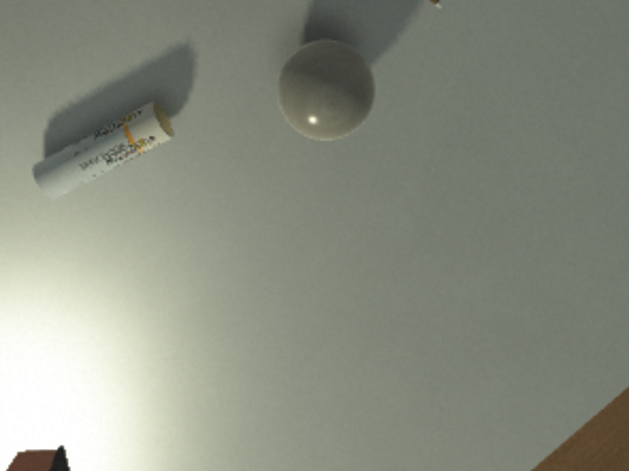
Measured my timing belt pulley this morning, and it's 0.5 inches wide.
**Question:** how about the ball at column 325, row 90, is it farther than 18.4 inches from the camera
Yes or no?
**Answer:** No.

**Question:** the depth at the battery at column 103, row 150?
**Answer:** ~13.9 inches.

